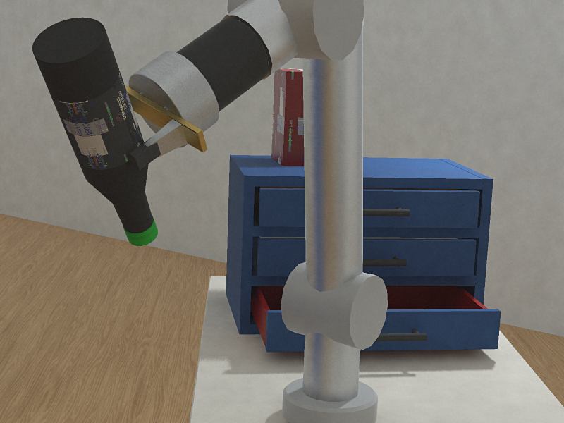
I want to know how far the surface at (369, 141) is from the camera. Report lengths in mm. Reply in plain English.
4315 mm or so.
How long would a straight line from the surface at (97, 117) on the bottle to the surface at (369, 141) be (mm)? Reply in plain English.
It comes to 3572 mm.
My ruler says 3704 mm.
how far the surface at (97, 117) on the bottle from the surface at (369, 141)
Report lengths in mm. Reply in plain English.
3704 mm
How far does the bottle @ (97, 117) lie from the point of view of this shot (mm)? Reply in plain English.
The depth is 822 mm.
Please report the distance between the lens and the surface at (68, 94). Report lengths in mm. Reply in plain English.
Depth: 803 mm.
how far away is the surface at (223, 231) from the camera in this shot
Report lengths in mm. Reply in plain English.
5068 mm from the camera.
